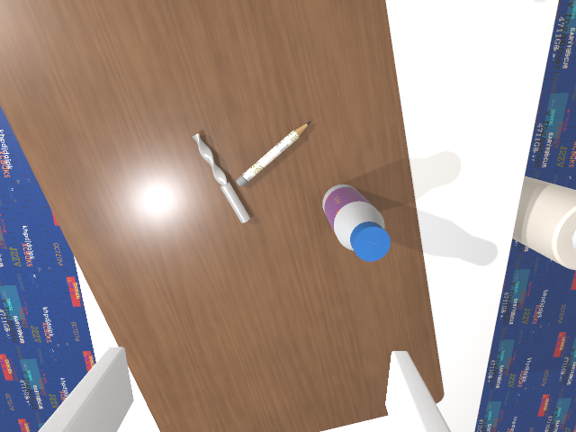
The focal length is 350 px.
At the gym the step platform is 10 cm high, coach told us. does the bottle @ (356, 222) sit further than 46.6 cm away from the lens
no
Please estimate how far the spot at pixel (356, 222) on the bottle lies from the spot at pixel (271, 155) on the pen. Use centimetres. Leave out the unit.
12.7
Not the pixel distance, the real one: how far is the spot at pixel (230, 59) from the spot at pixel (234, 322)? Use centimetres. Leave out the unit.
30.4
